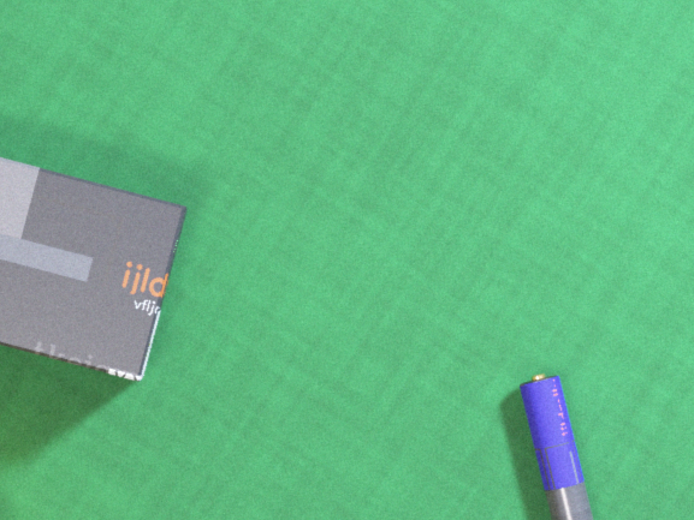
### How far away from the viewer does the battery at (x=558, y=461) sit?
around 26.3 inches

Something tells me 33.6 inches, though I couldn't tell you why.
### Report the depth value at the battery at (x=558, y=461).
around 26.3 inches

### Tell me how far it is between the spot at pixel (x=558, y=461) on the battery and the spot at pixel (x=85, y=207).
around 5.5 inches

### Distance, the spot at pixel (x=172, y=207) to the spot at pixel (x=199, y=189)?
around 1.4 inches

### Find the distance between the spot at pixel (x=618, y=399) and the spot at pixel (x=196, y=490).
around 4.4 inches

